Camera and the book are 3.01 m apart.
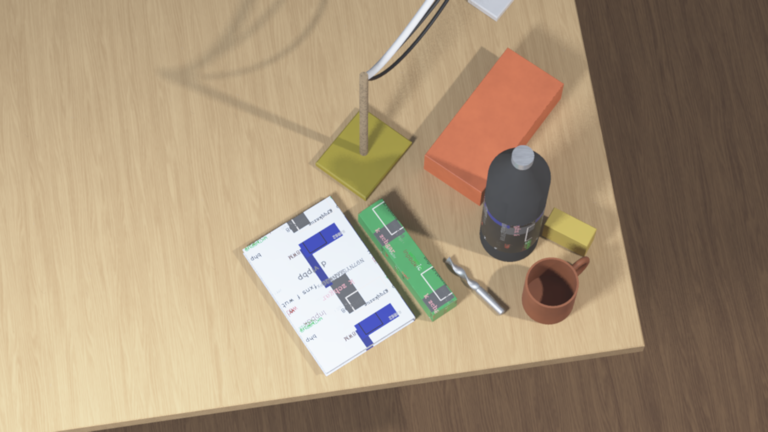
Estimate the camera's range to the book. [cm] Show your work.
Depth ≈ 301.0 cm (from the question)
There's nothing to calculate: the depth is 301.0 cm.
